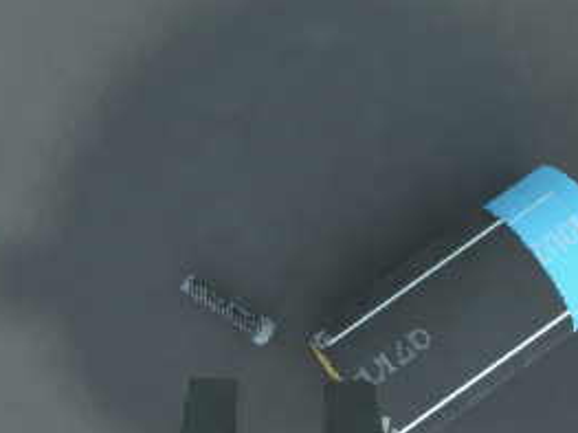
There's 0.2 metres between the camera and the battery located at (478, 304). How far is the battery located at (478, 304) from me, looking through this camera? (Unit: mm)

200 mm

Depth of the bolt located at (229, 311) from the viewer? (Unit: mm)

about 212 mm

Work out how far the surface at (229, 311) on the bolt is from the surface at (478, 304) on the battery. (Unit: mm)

about 45 mm

